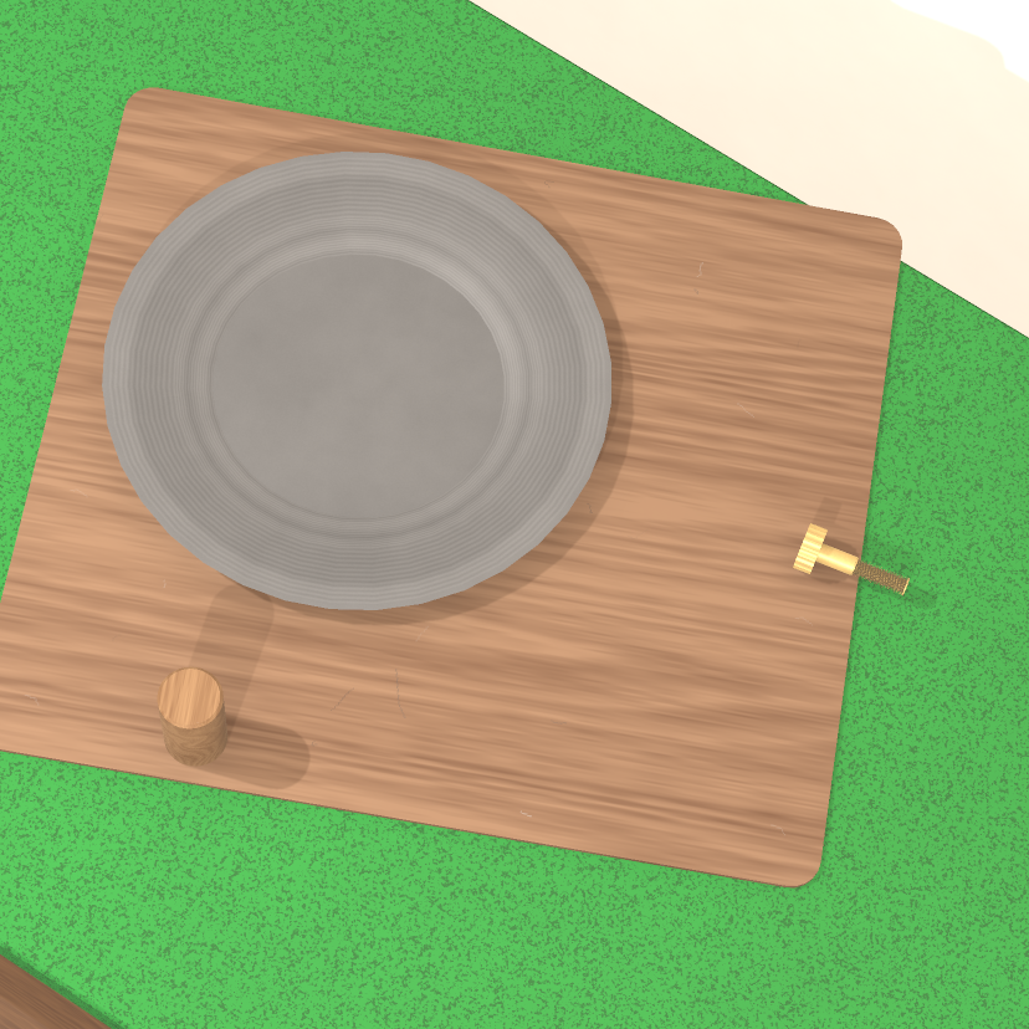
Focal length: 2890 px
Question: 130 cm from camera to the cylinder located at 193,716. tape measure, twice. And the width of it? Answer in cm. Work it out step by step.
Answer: Depth = 130.0 cm (as stated)
Edge pixels: (160, 721), (224, 712)
Size in pixels = √((224 − 160)² + (721 − 712)²) = 65 px
Physical size = depth × size in pixels ÷ focal length = 130.0 × 65 ÷ 2890 = 2.9 cm
